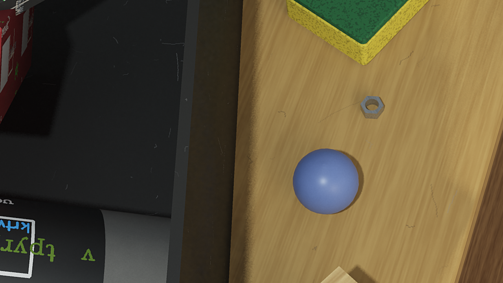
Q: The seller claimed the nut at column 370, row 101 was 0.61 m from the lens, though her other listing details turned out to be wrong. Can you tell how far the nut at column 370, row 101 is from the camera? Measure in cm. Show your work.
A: Actual size ≈ 1.4 cm
Endpoints: (360, 107), (383, 107)
Apparent size = 383 - 360 = 23 px
Focal length ≈ 1330 px
Depth = focal length * actual size / apparent size = 1330 * 1.4 / 23 = 81.0 cm
